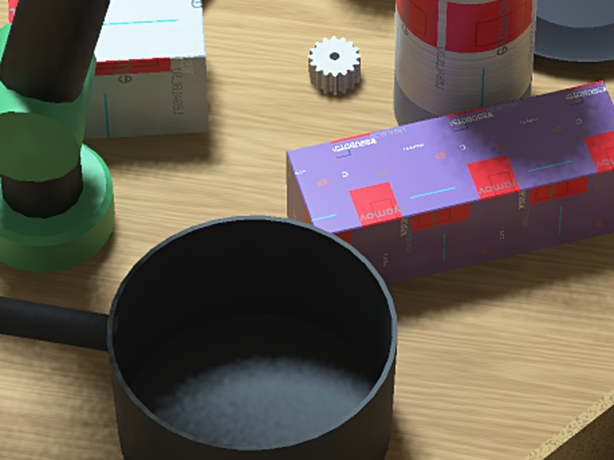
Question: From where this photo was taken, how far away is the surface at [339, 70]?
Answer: 2.46 m

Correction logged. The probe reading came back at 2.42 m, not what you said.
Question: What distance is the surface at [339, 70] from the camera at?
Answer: 2.42 m

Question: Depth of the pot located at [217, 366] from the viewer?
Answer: 2.3 m

